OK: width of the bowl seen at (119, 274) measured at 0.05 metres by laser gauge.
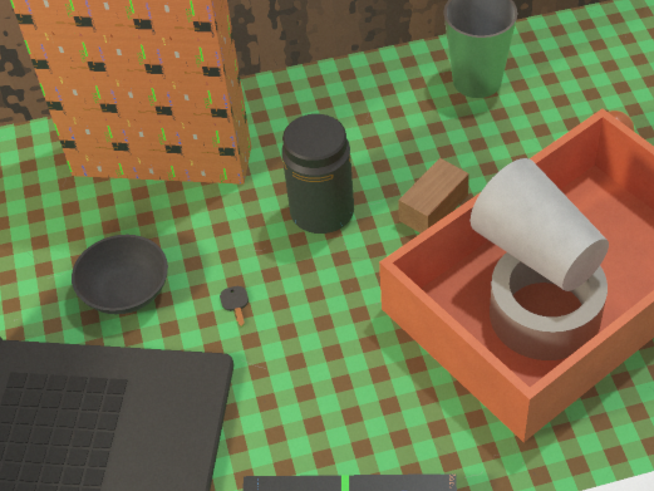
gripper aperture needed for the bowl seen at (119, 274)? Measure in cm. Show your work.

Actual size = 5.0 cm (your figure)
So the width is 5.0 cm.
